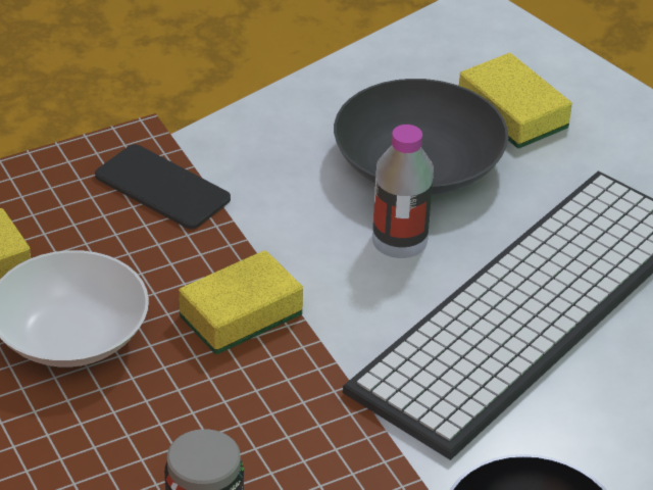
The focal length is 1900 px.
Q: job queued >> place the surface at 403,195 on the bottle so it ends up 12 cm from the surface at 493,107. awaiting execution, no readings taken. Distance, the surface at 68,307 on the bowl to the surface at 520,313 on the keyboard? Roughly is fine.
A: 45 cm
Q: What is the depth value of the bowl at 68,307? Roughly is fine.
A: 190 cm
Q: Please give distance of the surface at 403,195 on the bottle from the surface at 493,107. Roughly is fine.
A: 23 cm
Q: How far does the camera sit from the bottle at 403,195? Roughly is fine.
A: 191 cm
